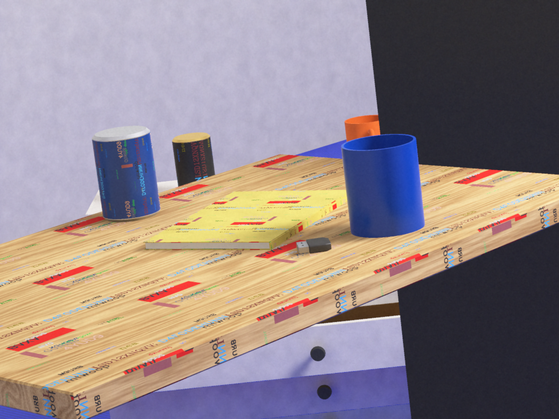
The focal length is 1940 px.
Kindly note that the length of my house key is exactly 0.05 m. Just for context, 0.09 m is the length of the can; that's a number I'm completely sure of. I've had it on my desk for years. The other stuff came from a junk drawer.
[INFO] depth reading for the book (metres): 1.74
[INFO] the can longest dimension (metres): 0.09
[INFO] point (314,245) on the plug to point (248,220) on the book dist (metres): 0.13
